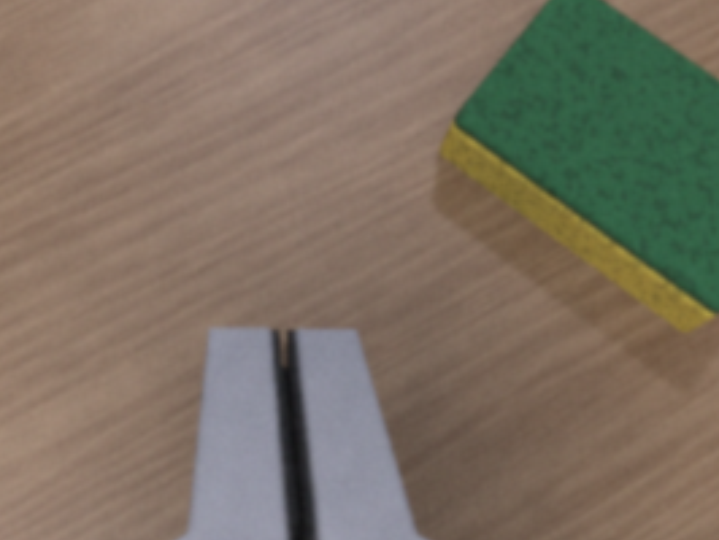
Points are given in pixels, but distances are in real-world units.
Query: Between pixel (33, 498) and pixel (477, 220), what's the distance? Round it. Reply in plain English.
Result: Roughly 16 cm.
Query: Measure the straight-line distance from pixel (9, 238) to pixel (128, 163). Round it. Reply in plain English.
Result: Approximately 4 cm.
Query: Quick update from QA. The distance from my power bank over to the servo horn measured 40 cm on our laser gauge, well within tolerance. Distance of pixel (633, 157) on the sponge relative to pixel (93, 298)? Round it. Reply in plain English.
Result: Roughly 16 cm in a straight line.
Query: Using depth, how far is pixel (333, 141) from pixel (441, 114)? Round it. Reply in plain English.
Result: About 4 cm apart.
